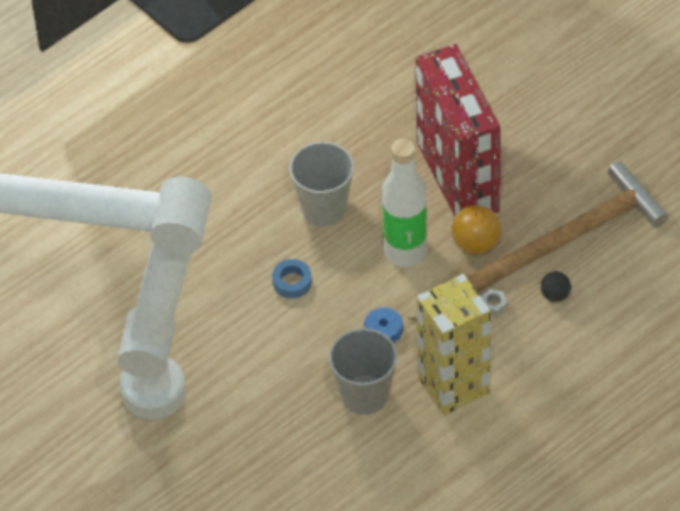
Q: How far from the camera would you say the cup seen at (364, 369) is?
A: approx. 4.59 metres
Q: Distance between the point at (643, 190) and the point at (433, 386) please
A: approx. 0.44 metres
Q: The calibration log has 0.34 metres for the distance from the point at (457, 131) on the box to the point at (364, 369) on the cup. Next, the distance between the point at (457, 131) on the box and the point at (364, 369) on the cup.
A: 0.34 metres
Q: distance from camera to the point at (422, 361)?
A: approx. 4.48 metres
